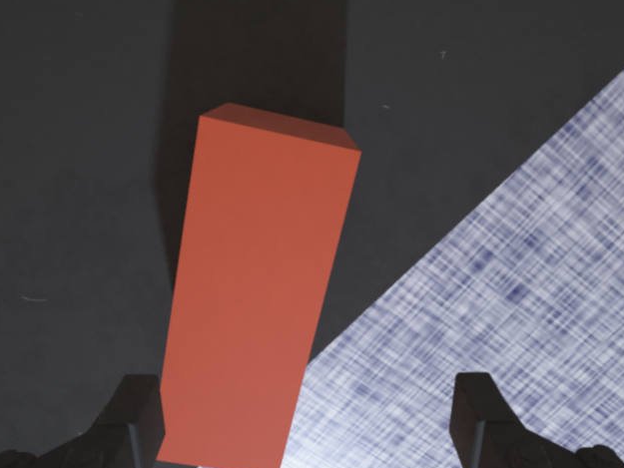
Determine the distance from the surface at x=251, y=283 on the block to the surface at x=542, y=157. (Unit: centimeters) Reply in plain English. The distance from the surface at x=251, y=283 on the block to the surface at x=542, y=157 is 12.5 centimeters.
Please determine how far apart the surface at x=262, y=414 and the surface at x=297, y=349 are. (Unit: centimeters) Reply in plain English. The direct distance between the surface at x=262, y=414 and the surface at x=297, y=349 works out to 2.7 centimeters.
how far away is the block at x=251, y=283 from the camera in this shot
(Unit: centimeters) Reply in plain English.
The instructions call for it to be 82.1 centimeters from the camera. In camera coordinates, the block at x=251, y=283 has a depth of 14.1 centimeters.
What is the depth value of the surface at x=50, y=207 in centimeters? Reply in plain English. The surface at x=50, y=207 sits 18.7 centimeters from the camera.
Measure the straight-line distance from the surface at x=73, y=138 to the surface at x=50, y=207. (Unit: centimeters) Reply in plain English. The surface at x=73, y=138 and the surface at x=50, y=207 are 2.9 centimeters apart.
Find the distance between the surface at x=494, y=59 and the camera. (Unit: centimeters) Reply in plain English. The surface at x=494, y=59 sits 17.3 centimeters from the camera.
